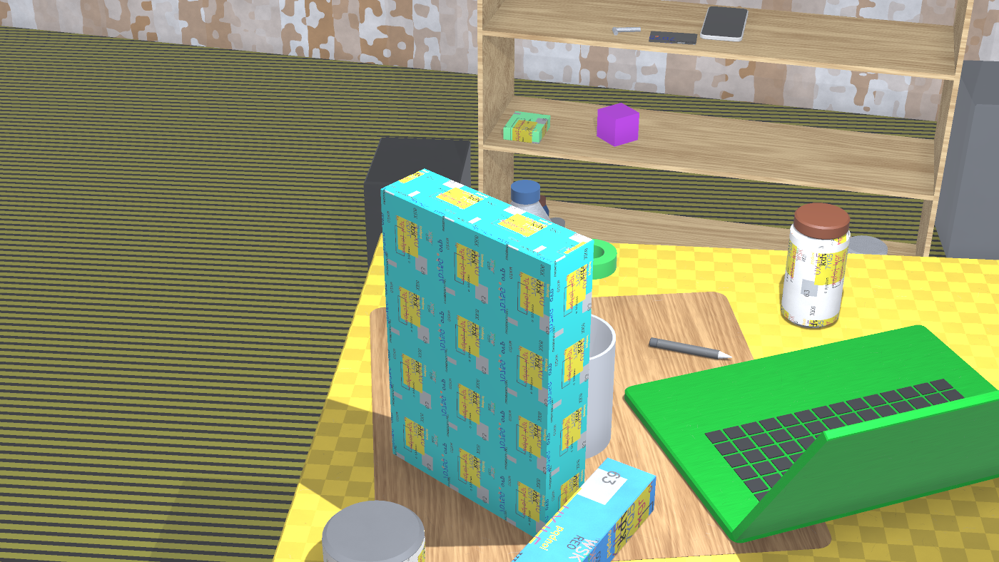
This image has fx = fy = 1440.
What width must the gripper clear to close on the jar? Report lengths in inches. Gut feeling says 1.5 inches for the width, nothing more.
2.4

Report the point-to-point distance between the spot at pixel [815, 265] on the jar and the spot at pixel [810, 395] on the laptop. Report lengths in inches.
6

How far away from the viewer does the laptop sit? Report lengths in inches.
55.1

